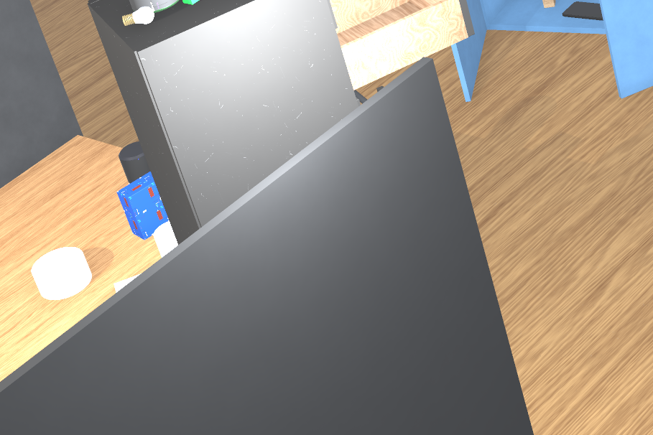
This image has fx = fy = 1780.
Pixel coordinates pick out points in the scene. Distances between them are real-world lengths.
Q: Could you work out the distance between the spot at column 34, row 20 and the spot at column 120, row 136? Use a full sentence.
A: Measured in 3D, the distance from the spot at column 34, row 20 to the spot at column 120, row 136 is 1.5 meters.
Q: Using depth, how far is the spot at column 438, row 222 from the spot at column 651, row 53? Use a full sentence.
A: In the real scene, the spot at column 438, row 222 and the spot at column 651, row 53 are separated by 1.78 meters, point to point.
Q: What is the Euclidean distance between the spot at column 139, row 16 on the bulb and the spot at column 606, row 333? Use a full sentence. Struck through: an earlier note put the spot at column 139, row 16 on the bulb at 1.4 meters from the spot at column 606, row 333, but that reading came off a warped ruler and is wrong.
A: The Euclidean distance from the spot at column 139, row 16 on the bulb to the spot at column 606, row 333 measures 1.48 meters.
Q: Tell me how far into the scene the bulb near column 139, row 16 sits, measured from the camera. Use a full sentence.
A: The bulb near column 139, row 16 sits 2.74 meters from the camera.
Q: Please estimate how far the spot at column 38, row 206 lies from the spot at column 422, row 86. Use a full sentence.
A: The 3D distance between the spot at column 38, row 206 and the spot at column 422, row 86 comes to 1.07 meters.
